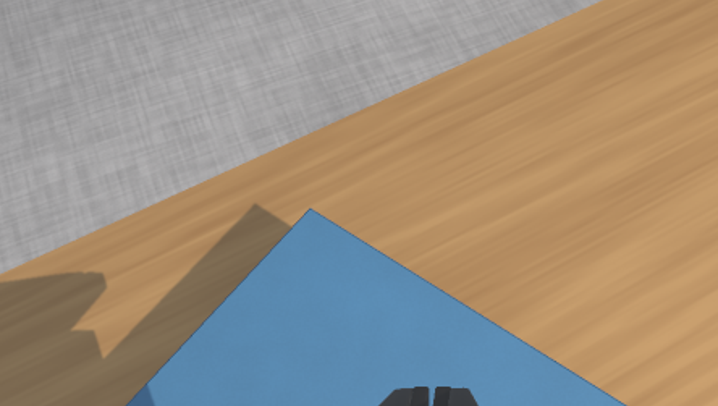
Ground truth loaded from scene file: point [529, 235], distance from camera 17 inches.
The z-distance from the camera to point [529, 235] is 17 inches.
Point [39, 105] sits 19.8 inches from the camera.
